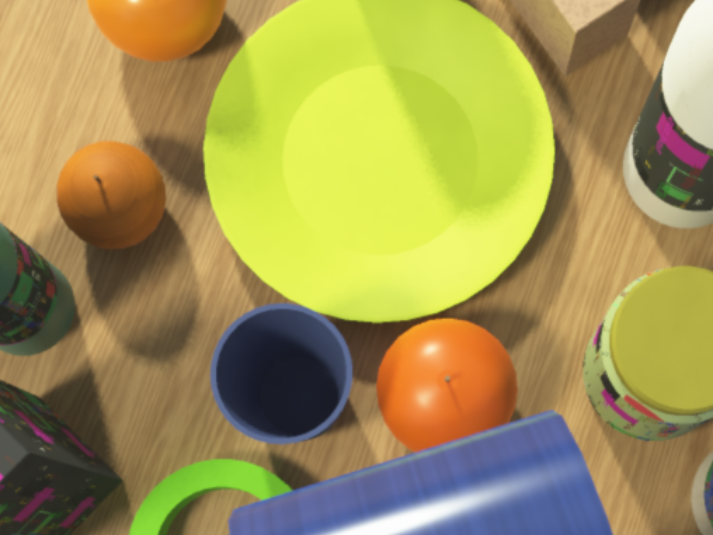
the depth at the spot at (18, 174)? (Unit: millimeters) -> ~873 mm
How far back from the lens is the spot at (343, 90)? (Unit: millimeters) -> ~868 mm
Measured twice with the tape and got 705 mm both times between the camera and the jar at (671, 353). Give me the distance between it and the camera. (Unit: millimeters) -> 705 mm
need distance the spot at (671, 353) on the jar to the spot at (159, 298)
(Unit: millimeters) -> ~315 mm
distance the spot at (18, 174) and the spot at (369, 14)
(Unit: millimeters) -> ~234 mm
